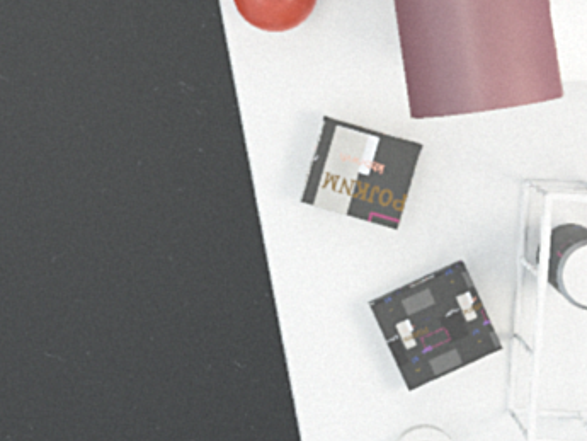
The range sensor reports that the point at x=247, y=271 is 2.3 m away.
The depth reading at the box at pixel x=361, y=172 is 1.5 m.
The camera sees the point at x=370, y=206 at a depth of 1.5 m.
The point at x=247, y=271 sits 2.3 m from the camera.
